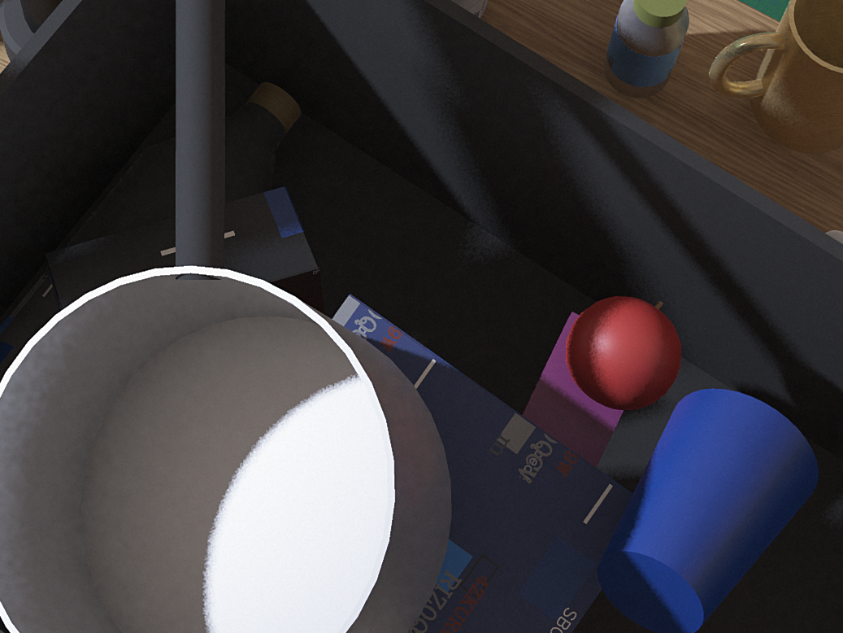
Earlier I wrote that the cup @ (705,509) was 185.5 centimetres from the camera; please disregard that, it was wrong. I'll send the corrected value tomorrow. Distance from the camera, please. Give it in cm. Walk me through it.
True size ≈ 12.1 cm
Opposite edges: (613, 606), (776, 410)
Size in the image = √((776 - 613)² + (606 - 410)²) = 255 px
Focal length ≈ 2100 px
Depth = focal length · true size / size in the image = 2100 · 12.1 / 255 = 99.6 cm
